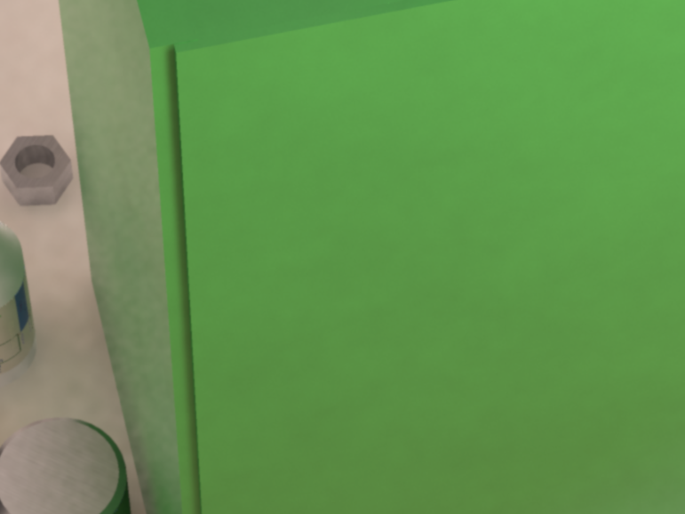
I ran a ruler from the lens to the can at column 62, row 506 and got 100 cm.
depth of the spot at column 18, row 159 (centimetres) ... 117
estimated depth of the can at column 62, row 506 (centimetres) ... 100
